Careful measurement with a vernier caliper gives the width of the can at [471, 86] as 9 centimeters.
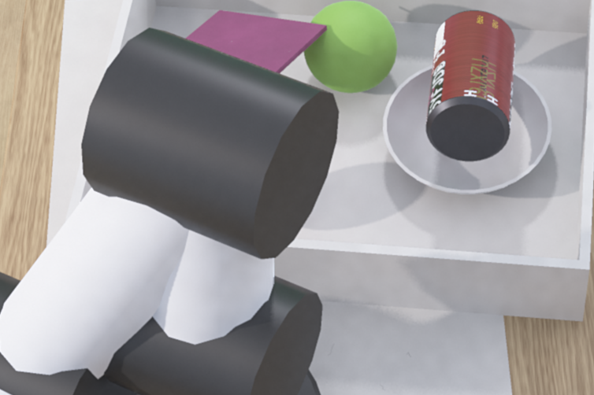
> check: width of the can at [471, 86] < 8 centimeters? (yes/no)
No.
